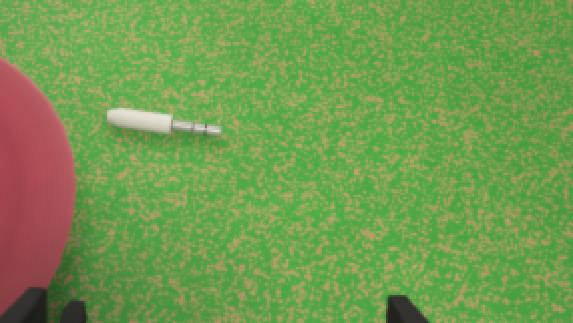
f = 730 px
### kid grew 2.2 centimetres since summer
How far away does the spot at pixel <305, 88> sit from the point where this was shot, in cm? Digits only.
46.3

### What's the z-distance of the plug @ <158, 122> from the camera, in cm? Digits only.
42.1

